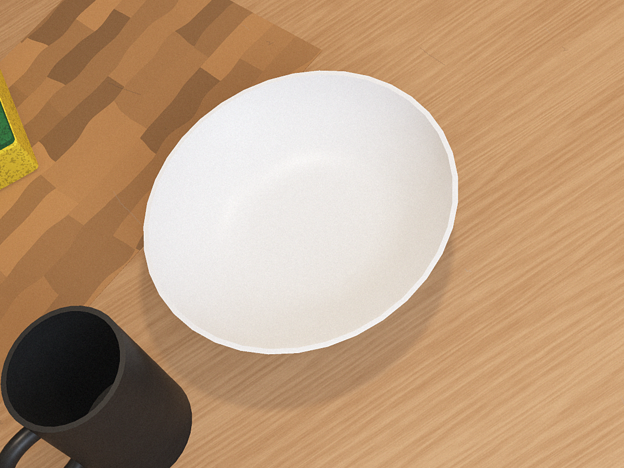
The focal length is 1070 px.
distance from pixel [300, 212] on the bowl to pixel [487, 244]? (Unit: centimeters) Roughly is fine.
11

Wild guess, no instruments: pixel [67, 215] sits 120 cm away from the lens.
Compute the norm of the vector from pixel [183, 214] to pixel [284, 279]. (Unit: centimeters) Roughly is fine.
8

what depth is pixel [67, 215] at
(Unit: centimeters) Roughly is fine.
70

